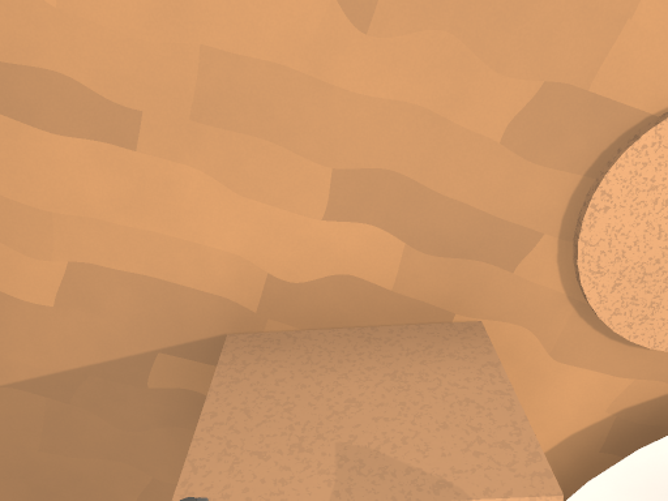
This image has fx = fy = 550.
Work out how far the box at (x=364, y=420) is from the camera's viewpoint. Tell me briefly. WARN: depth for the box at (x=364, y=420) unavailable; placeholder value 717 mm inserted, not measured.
Around 162 mm.
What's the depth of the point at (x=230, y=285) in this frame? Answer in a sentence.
I'd estimate 203 mm.
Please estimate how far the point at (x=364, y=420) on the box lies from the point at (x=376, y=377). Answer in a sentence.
It comes to 21 mm.
